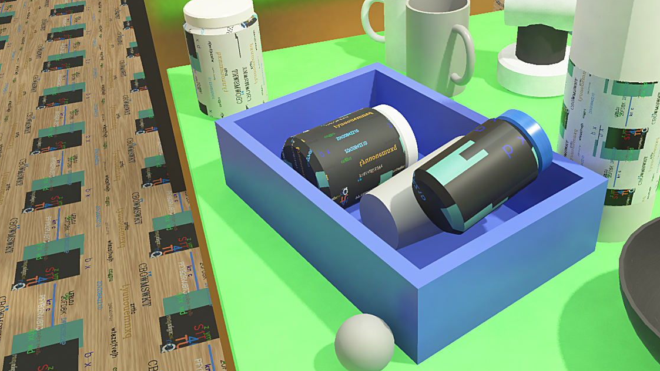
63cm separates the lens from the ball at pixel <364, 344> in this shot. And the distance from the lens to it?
Depth: 63cm.
